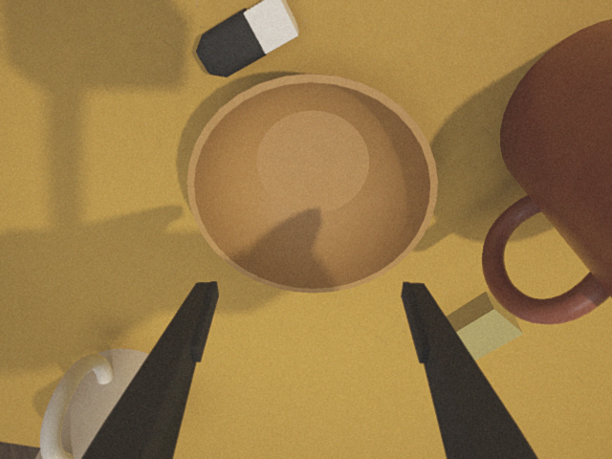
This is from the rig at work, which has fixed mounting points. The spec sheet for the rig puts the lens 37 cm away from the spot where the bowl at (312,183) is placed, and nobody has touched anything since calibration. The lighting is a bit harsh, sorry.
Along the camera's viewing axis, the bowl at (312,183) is 37 cm out.
